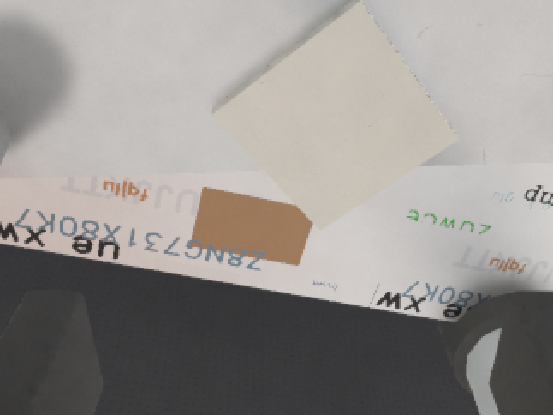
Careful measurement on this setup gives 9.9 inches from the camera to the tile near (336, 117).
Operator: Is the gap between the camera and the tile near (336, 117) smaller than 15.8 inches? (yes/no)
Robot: Yes.
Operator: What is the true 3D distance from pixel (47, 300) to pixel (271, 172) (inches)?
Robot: 7.6 inches
